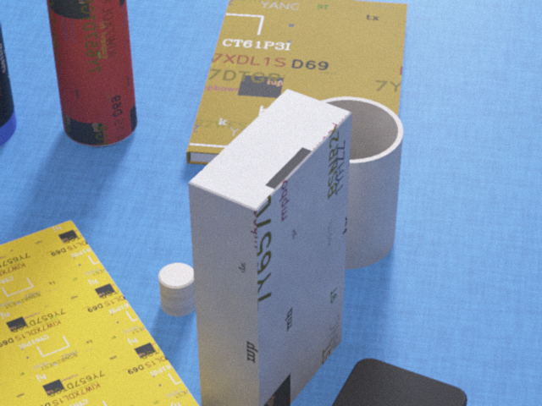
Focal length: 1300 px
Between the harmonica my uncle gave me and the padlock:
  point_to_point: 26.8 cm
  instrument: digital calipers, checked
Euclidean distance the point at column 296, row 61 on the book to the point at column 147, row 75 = 11.4 cm
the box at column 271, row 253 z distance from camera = 64 cm
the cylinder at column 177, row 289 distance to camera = 77.7 cm
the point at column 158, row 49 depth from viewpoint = 101.5 cm
